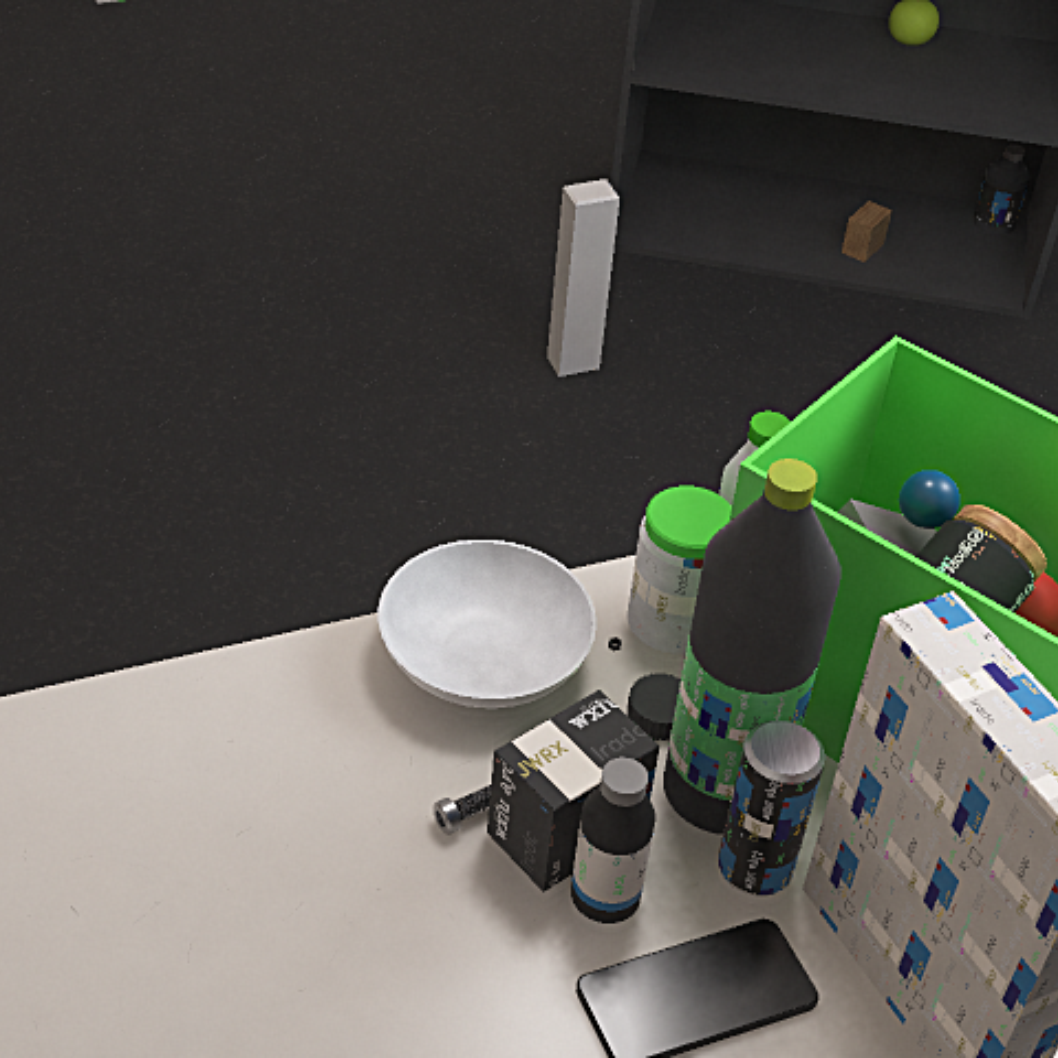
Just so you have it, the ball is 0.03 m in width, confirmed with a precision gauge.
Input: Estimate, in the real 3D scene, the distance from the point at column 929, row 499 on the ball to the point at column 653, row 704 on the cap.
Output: 0.18 m
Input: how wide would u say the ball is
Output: 0.03 m
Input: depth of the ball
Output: 0.97 m
